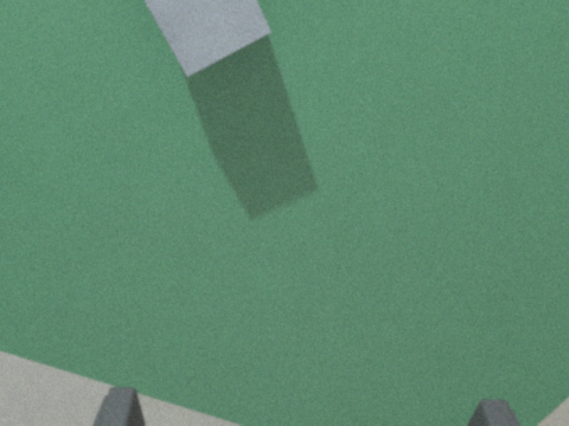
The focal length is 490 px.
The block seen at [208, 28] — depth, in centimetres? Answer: 26.4 cm from the camera.
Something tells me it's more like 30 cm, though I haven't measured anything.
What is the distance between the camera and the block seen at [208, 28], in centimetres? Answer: Depth: 26.4 cm.
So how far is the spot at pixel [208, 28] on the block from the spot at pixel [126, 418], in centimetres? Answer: I'd say 21.4 cm.
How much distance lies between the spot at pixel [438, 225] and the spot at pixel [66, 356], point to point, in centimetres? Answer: Roughly 33.9 cm.
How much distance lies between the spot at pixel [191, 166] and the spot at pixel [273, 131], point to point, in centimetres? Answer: 6.5 cm
